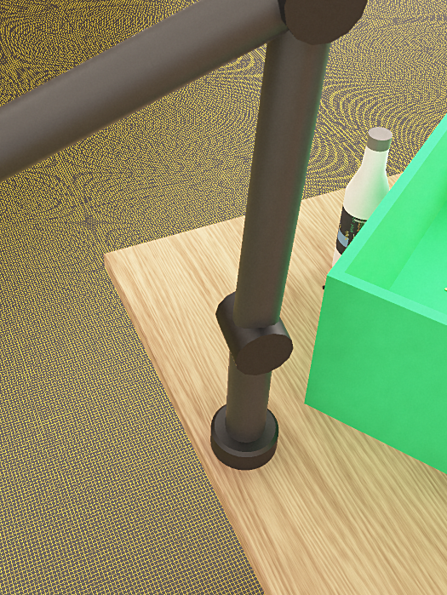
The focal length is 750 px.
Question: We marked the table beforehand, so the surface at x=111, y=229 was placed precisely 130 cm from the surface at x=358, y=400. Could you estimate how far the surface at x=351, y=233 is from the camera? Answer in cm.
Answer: 79 centimeters

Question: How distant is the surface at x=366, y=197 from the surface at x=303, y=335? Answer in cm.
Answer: 15.5 centimeters

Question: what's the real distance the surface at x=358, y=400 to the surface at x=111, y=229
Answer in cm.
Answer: 130 centimeters

